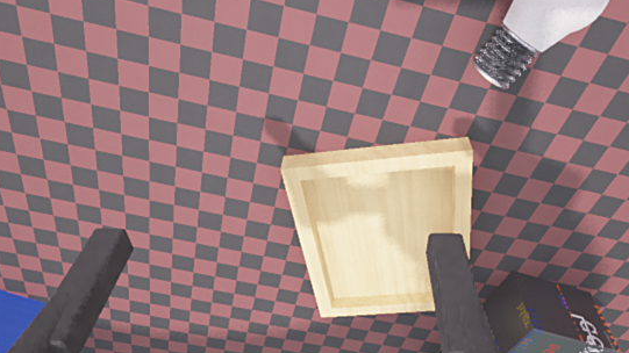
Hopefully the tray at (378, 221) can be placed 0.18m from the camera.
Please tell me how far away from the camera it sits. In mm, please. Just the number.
222

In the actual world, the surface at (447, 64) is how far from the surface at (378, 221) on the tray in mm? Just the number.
85

